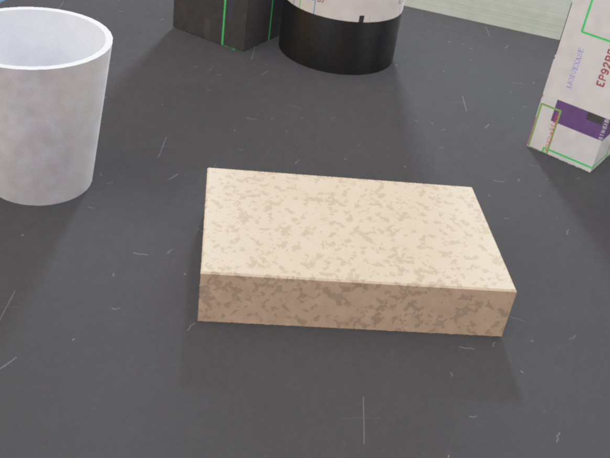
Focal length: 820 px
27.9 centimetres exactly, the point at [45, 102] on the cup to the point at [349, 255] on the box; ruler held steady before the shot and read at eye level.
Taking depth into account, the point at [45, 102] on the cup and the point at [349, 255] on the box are 27.9 centimetres apart.
